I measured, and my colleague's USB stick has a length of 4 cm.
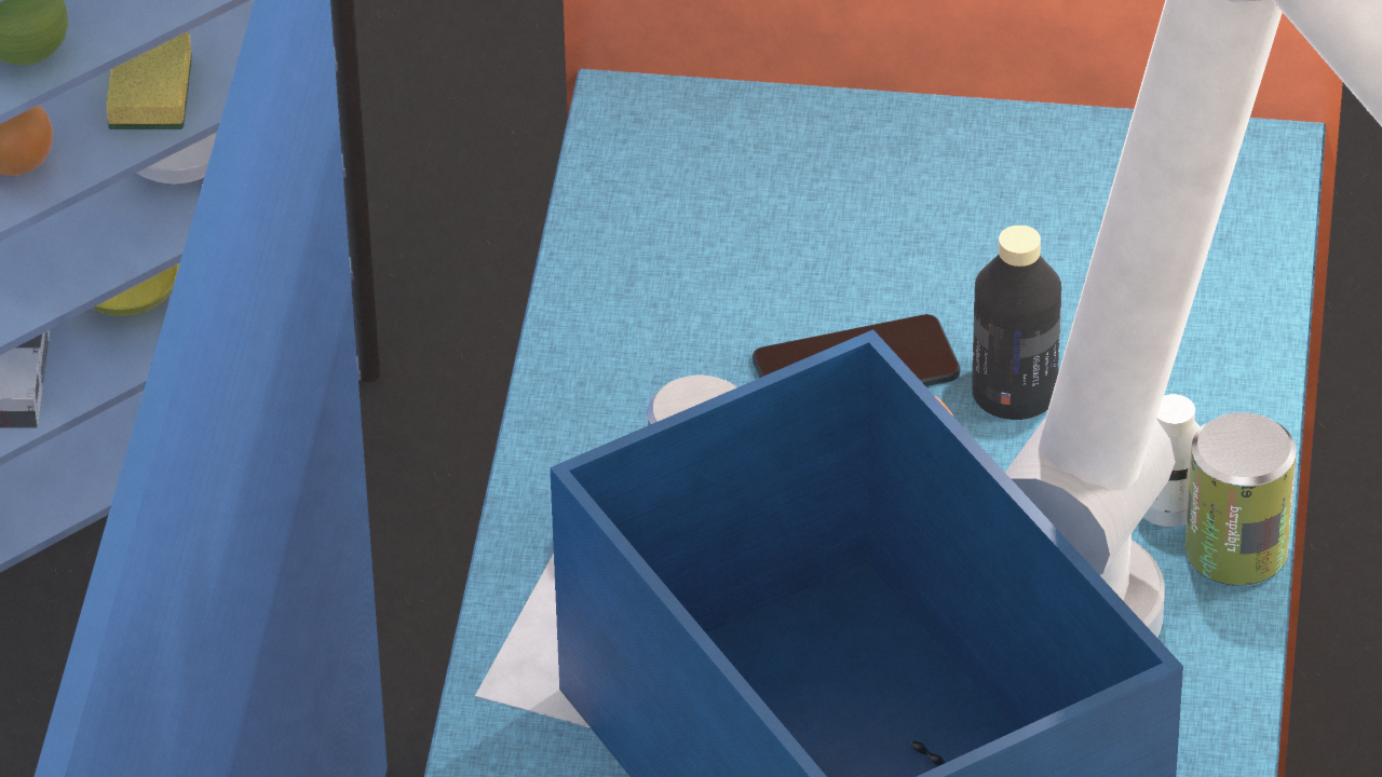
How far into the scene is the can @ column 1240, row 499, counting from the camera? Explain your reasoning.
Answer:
Physical size ≈ 7.3 cm
Edges: (1189, 495), (1291, 502)
Size in the image = √((1291 - 1189)² + (502 - 495)²) = 102 px
Focal length ≈ 5790 px
Distance from the camera = focal length × physical size / size in the image = 5790 × 7.3 / 102 = 414.4 cm
